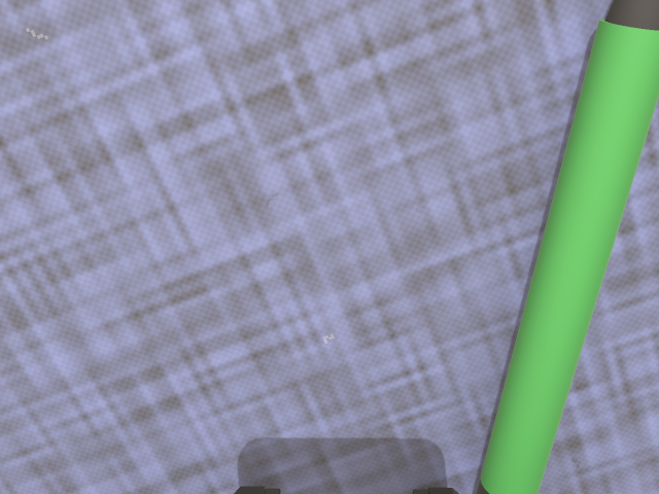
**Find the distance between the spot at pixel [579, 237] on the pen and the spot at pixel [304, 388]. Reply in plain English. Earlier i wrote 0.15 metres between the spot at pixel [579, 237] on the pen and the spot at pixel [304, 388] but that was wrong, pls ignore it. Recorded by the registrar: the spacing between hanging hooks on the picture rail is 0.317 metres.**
~0.045 metres

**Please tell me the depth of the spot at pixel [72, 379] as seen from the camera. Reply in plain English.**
0.109 metres from the camera.

